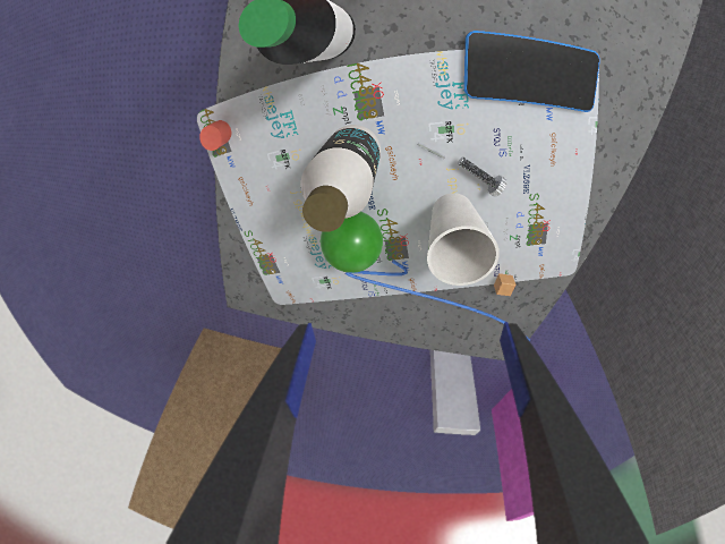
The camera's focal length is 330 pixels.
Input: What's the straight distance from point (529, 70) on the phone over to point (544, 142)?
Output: 8.2 cm.
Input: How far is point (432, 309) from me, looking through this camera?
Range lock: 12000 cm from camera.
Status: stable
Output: Roughly 46.1 cm. The 12000 cm figure must have the wrong number or unit.
